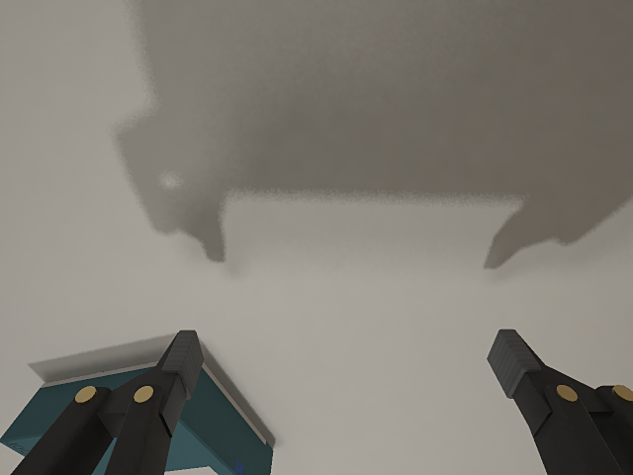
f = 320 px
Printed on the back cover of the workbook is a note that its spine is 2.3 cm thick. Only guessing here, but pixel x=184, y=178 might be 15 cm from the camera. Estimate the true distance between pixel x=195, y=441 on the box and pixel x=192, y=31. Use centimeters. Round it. 16
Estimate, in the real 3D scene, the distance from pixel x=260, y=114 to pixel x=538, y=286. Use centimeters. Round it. 13
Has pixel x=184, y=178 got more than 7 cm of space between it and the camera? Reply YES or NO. YES
